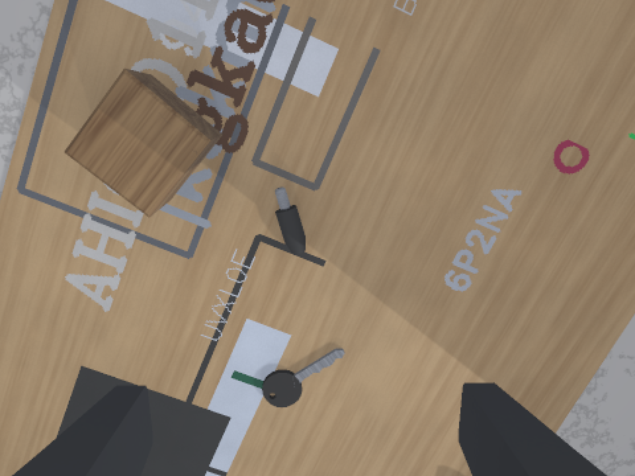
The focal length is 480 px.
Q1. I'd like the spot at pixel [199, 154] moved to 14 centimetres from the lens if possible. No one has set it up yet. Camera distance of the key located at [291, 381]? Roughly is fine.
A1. around 27 centimetres

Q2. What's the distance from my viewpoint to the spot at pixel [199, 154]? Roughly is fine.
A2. around 20 centimetres

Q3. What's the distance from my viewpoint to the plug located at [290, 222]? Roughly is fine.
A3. around 24 centimetres

